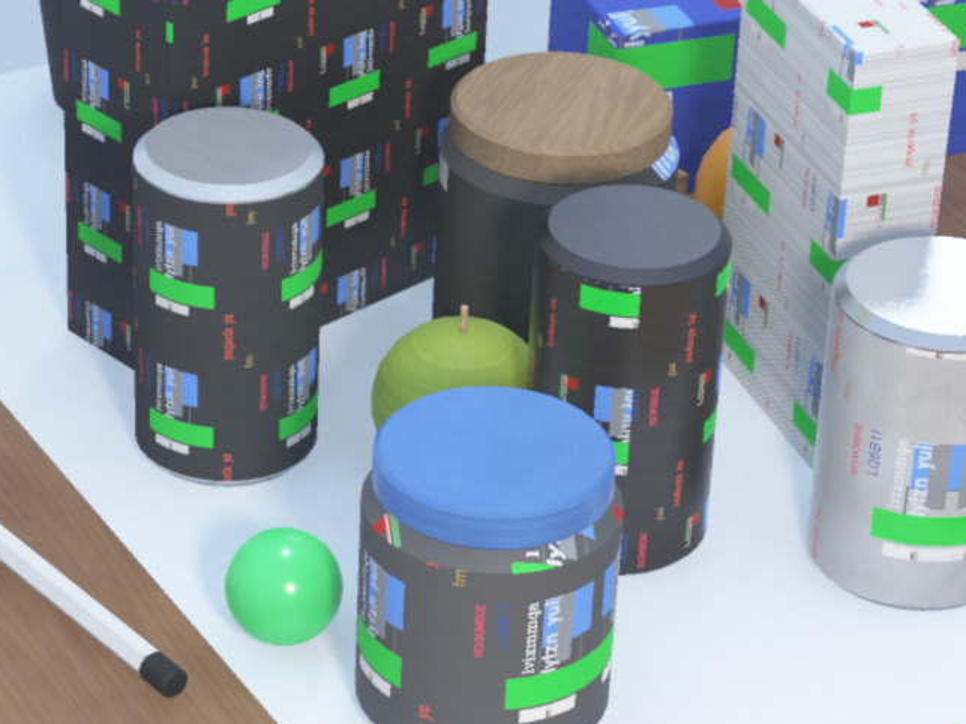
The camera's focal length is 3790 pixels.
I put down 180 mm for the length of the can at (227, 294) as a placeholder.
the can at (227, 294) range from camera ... 1304 mm
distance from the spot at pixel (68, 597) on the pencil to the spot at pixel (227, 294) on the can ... 120 mm
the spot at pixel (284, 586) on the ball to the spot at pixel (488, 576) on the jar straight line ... 99 mm
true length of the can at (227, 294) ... 134 mm
